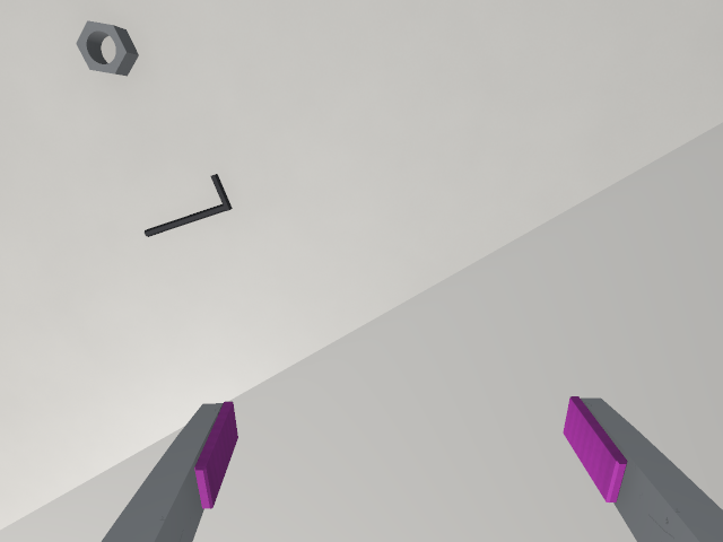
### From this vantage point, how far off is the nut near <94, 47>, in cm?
About 19.2 centimeters

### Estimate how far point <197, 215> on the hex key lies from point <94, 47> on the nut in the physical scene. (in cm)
About 8.3 centimeters

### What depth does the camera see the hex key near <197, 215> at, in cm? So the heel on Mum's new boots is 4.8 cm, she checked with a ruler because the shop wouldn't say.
About 21.7 centimeters

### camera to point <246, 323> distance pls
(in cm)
About 23.9 centimeters

